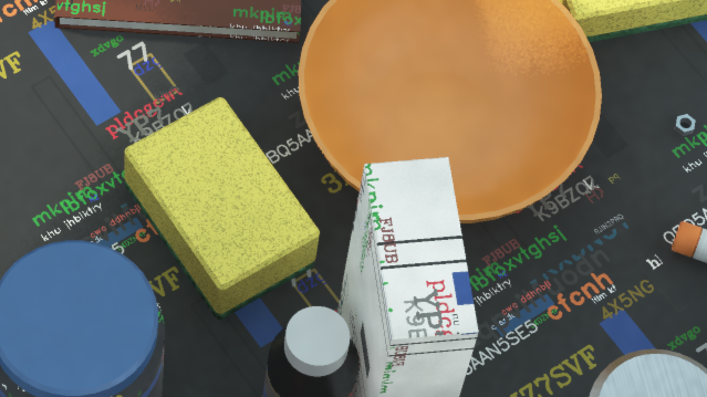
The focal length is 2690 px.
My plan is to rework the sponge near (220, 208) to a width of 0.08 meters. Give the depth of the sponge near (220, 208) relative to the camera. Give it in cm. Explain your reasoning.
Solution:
Physical size: about 6.7 cm
Edge pixels: (166, 244), (274, 169)
Apparent size = sqrt((274 - 166)^2 + (244 - 169)^2) = 131 px
Distance from the camera = focal length * physical size / apparent size = 2690 * 6.7 / 131 = 137.6 cm
